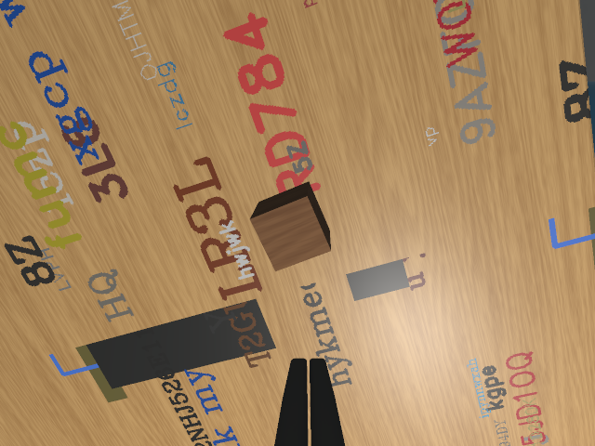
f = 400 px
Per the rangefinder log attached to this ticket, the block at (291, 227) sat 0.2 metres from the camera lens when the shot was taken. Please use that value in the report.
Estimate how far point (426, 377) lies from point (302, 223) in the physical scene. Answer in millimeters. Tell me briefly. It comes to 148 mm.
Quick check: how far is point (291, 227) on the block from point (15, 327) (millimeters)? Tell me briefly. Straight line: 212 mm.
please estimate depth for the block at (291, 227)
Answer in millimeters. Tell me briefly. That's 200 mm.
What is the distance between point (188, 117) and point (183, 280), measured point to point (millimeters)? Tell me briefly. 100 mm
